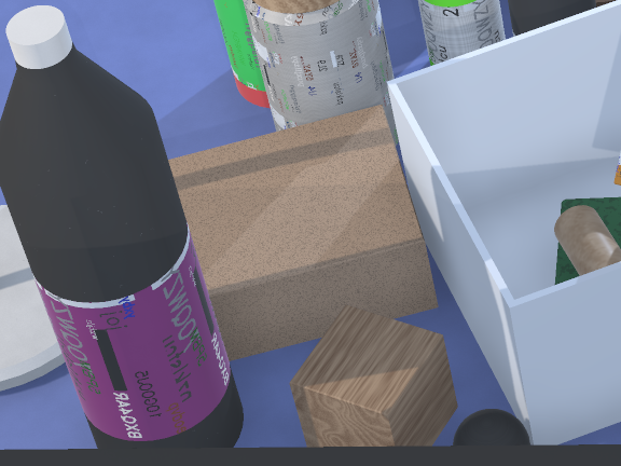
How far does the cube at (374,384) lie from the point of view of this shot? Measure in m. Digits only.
1.37
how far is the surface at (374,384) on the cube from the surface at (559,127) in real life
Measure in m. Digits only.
0.24
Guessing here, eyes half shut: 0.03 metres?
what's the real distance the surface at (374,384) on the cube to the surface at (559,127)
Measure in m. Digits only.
0.24
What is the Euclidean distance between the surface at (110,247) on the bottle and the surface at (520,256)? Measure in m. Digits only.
0.31
